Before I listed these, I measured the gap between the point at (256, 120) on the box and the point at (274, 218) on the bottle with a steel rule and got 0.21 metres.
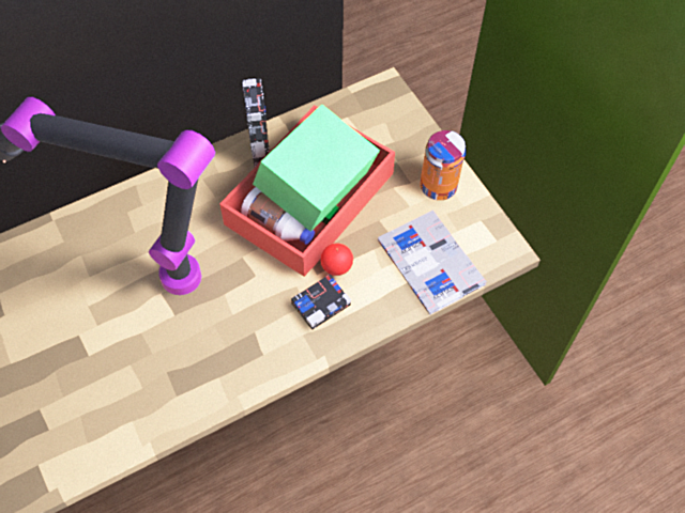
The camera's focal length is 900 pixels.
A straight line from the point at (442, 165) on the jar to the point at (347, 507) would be 1.25 metres long.
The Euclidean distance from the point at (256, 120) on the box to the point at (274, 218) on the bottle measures 0.21 metres.
